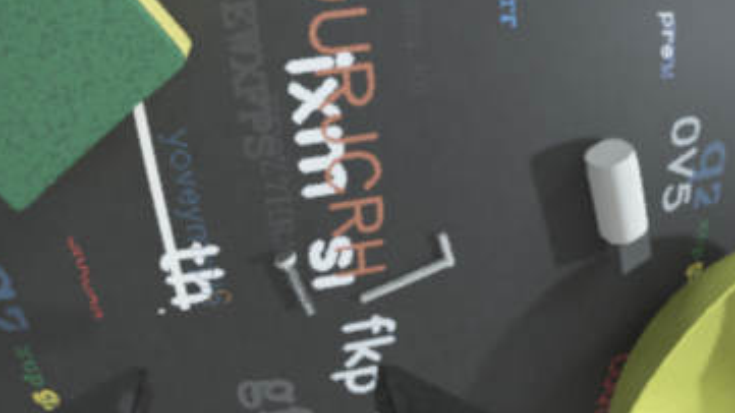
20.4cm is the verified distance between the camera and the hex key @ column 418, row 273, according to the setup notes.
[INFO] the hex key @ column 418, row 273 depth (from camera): 20.4cm
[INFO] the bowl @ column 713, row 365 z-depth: 28.5cm
